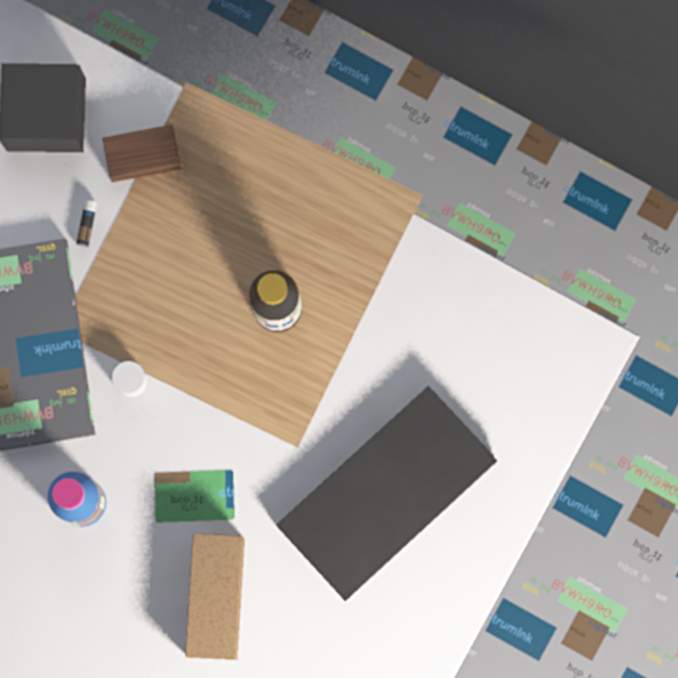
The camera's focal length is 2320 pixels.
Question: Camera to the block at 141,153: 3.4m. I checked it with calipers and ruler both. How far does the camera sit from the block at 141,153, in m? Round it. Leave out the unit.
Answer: 3.4

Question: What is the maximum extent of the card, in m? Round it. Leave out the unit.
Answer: 0.1

